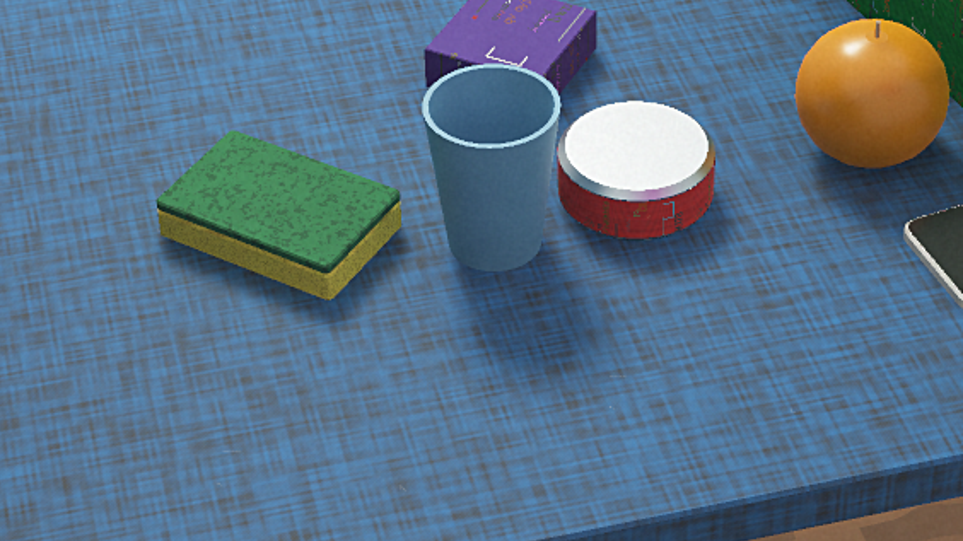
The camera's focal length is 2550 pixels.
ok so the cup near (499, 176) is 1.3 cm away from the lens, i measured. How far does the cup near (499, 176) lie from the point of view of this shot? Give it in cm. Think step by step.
1.3 cm can't be right, so I'll go by the picture.
Physical span ≈ 6.0 cm
Endpoints: (434, 167), (550, 167)
Apparent span = 550 − 434 = 116 px
Distance = focal length × physical span ÷ apparent span = 2550 × 6.0 ÷ 116 = 131.9 cm
